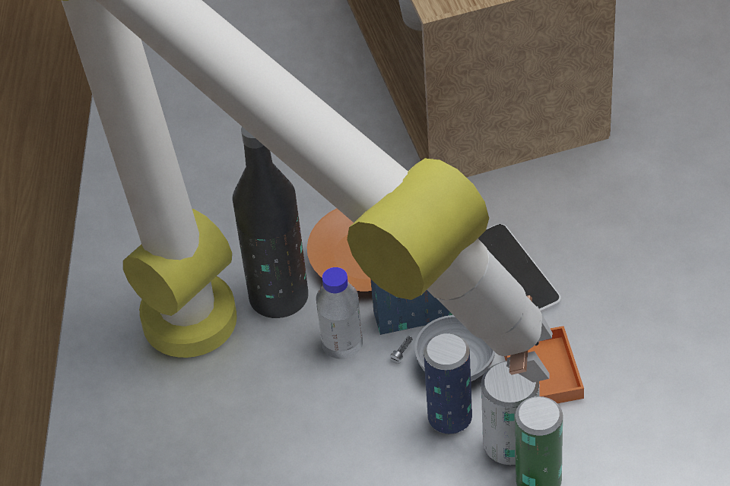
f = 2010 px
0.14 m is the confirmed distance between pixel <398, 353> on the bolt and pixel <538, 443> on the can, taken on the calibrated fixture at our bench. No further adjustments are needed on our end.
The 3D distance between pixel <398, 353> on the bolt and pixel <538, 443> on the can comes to 0.14 m.
